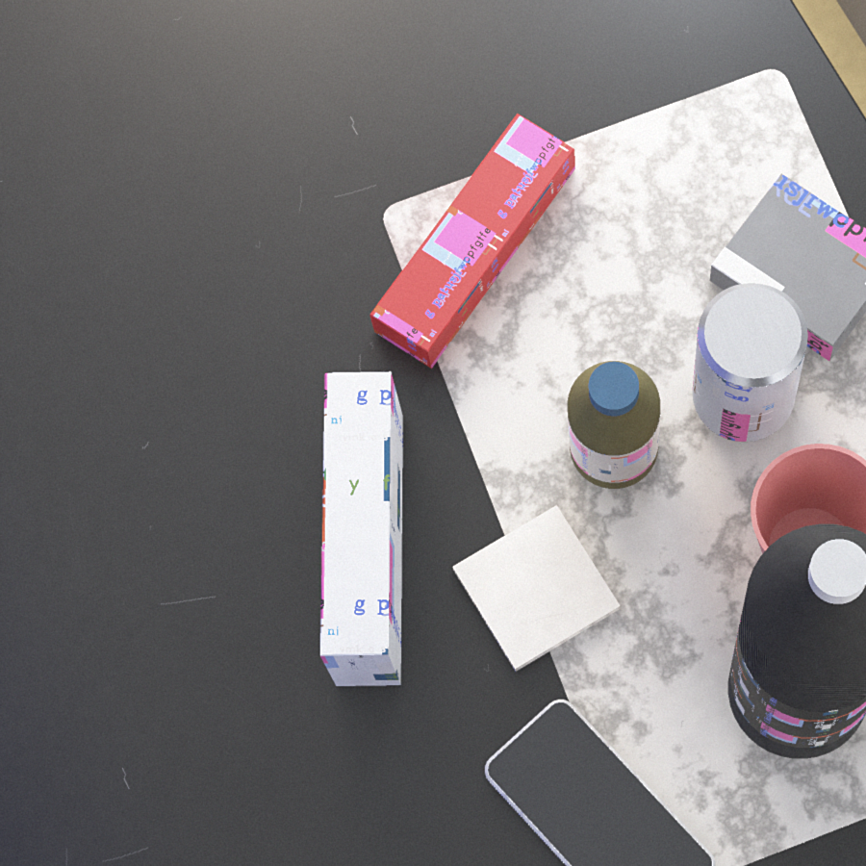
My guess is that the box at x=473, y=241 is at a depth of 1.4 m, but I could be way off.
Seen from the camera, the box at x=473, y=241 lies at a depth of 1.65 m.
